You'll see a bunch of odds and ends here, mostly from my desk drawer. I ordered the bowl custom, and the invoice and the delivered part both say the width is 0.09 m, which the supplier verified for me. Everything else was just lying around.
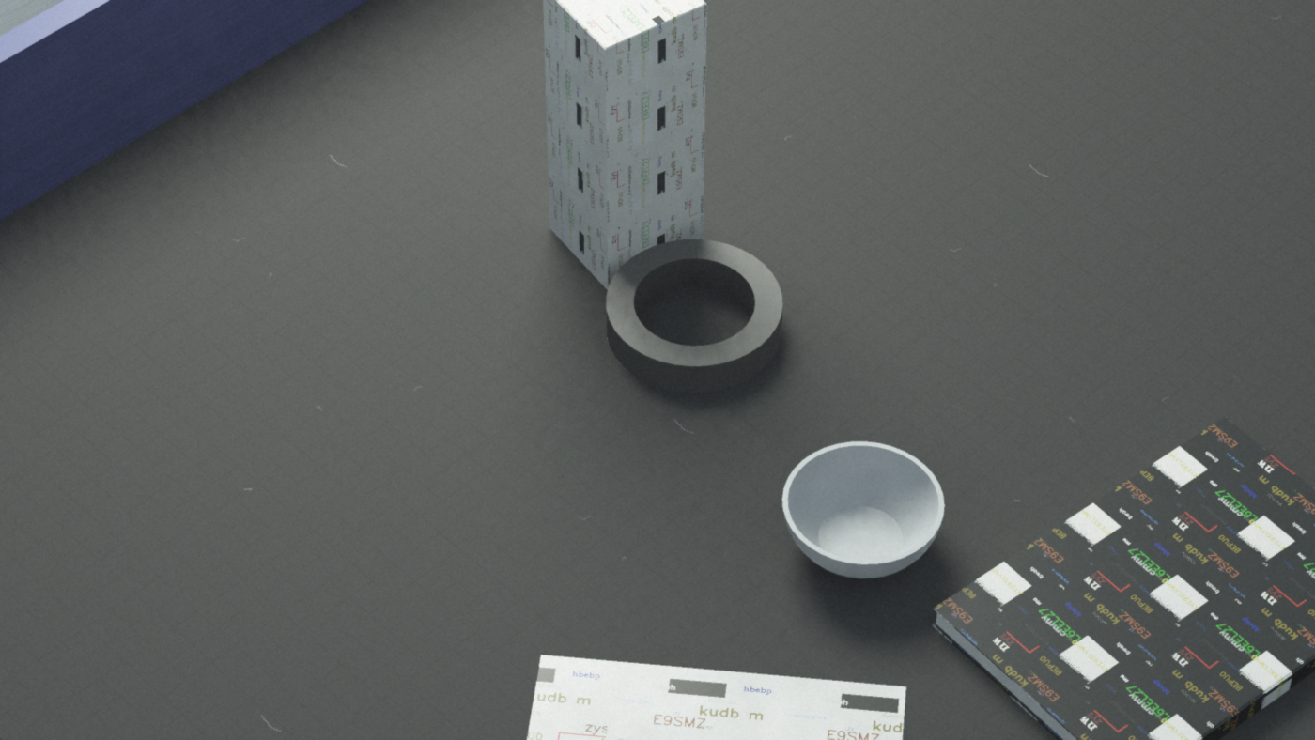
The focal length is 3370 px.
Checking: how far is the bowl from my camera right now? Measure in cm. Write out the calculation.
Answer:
Real size = 9.0 cm (given)
Edges: (783, 509), (943, 509)
Size in pixels = 943 - 783 = 160 px
Distance = focal length · real size / size in pixels = 3370 · 9.0 / 160 = 189.6 cm
